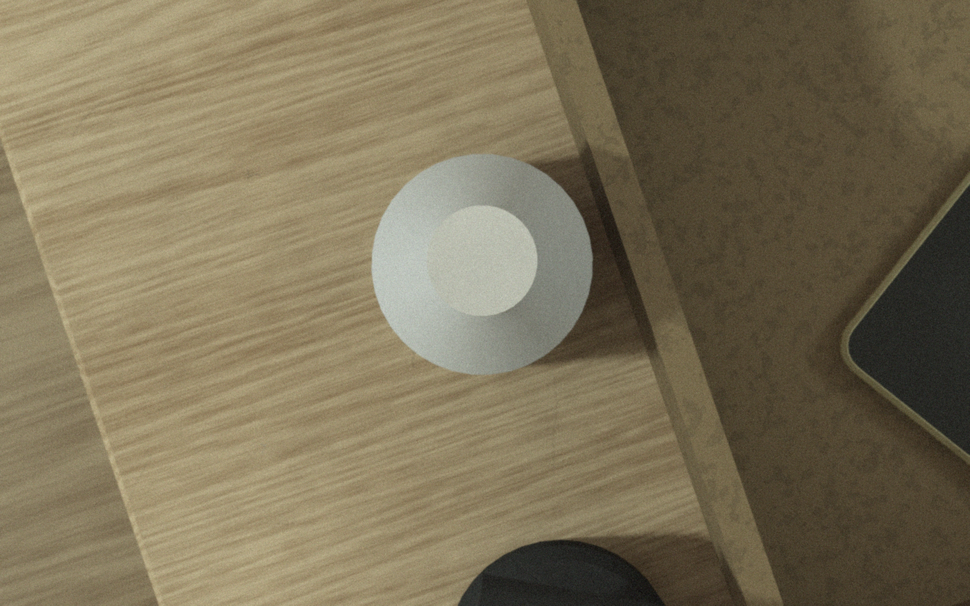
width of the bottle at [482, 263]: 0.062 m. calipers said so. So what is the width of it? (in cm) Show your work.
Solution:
Actual span ≈ 6.2 cm (given)
No estimate is needed, so the answer is 6.2 cm.
